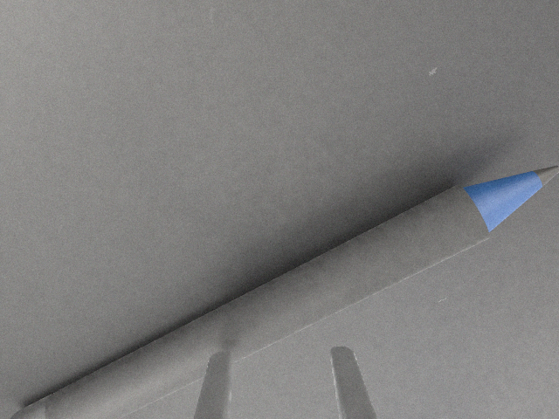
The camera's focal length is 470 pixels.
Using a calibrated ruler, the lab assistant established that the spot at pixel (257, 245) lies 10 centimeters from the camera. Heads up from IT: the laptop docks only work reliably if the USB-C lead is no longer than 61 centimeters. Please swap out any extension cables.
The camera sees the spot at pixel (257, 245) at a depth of 10 centimeters.
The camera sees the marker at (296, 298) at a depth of 10 centimeters.
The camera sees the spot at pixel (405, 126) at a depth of 9 centimeters.
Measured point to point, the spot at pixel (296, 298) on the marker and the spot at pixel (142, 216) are 4 centimeters apart.
